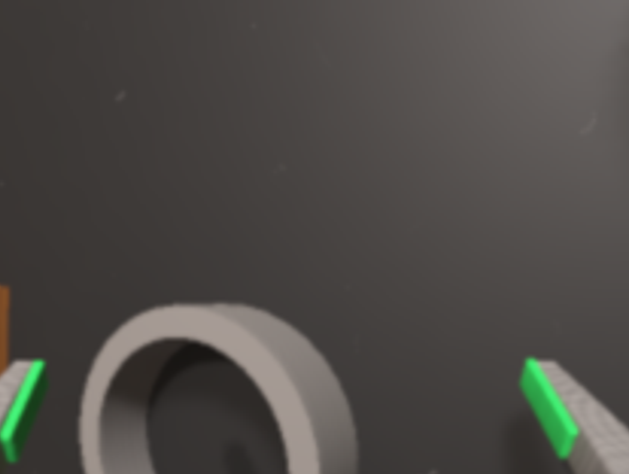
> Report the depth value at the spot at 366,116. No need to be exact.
7 inches.
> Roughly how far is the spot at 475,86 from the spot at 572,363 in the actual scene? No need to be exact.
3 inches.
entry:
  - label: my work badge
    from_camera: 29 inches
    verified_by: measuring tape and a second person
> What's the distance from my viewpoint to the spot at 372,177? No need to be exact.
7 inches.
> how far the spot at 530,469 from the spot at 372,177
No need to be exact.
4 inches.
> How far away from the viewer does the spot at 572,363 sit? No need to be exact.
6 inches.
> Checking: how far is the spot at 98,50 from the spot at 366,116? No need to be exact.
5 inches.
